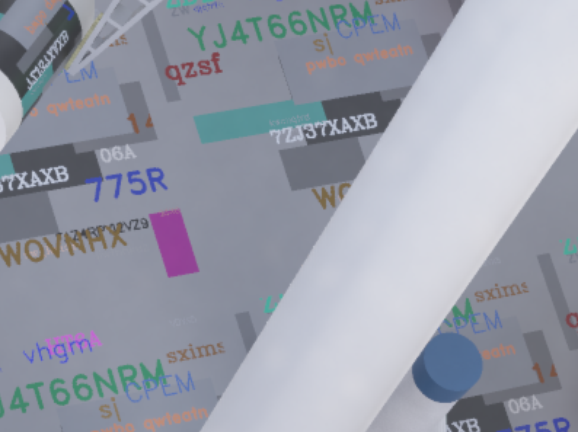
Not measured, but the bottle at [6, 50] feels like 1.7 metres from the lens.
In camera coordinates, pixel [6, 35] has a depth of 1.54 metres.
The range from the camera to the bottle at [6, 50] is 1.53 metres.
